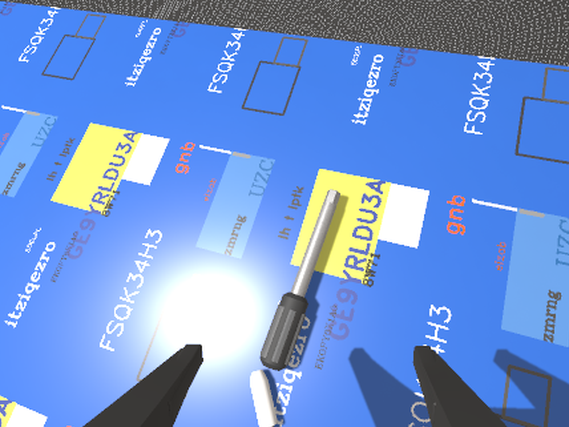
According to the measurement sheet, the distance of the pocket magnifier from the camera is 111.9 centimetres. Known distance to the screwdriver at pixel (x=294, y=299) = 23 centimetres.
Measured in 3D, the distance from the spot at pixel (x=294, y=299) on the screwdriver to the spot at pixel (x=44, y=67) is 33.3 centimetres.
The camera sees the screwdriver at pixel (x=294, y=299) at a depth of 23 centimetres.
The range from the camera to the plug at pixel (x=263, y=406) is 22.4 centimetres.
